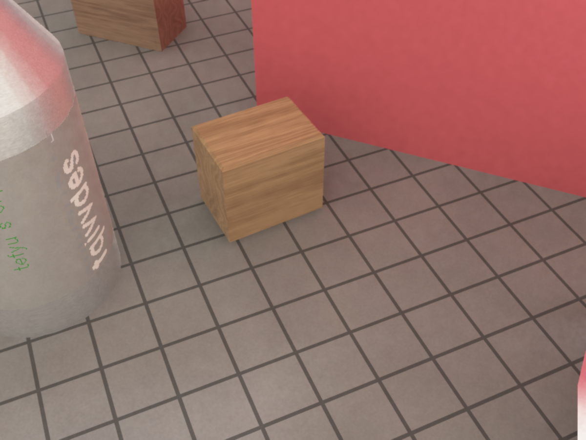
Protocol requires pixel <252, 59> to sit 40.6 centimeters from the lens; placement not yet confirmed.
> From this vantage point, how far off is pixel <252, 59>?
~33.8 centimeters.
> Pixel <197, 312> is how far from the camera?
~22.9 centimeters.
